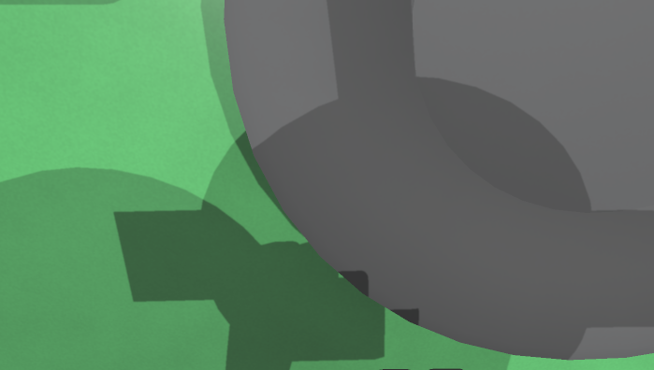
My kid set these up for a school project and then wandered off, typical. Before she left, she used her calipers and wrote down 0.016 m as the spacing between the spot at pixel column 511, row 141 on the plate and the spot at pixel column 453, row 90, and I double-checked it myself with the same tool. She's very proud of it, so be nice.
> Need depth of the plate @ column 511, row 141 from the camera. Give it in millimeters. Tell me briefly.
127 mm.
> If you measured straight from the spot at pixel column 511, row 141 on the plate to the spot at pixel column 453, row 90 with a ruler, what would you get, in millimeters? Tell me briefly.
Straight line: 16 mm.
